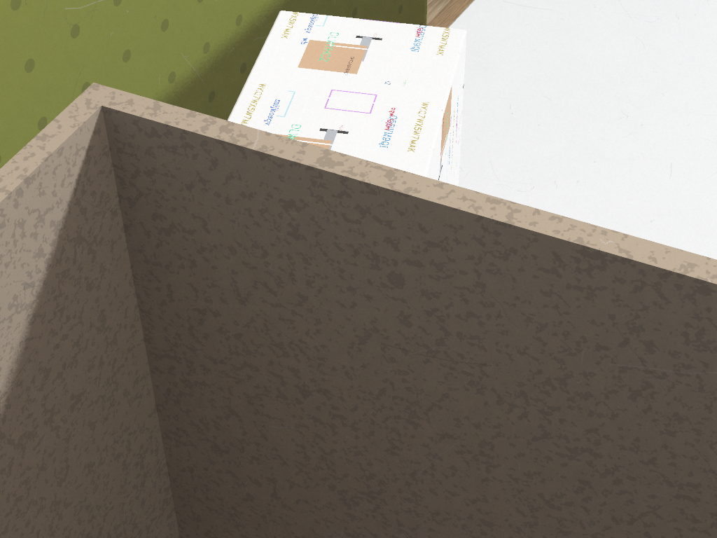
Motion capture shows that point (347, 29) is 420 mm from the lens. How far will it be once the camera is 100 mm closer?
320 mm
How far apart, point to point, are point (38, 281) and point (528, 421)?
Around 135 mm
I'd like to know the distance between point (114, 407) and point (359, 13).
Around 972 mm
